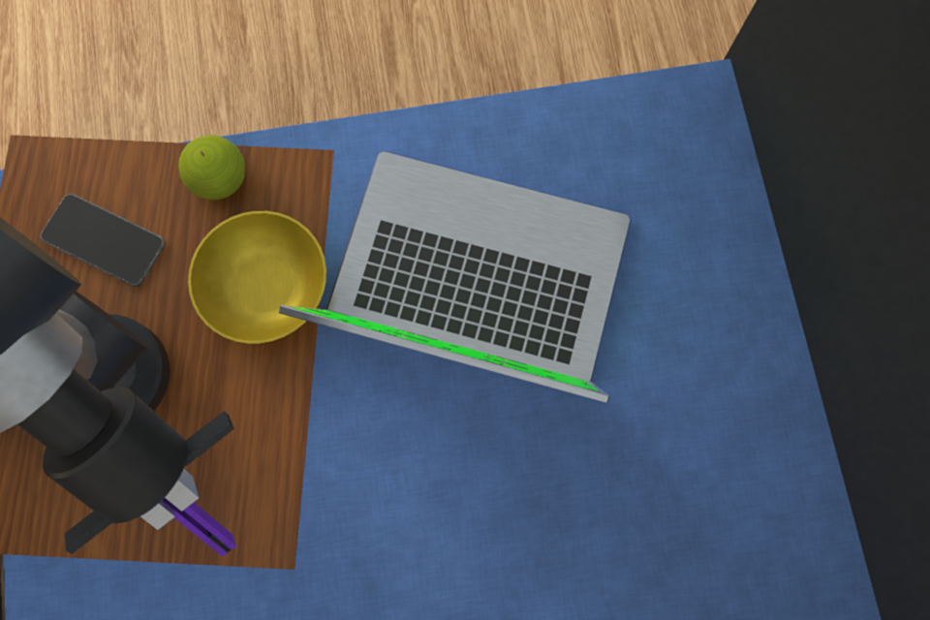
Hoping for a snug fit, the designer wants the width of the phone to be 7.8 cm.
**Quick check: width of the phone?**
About 6.9 cm

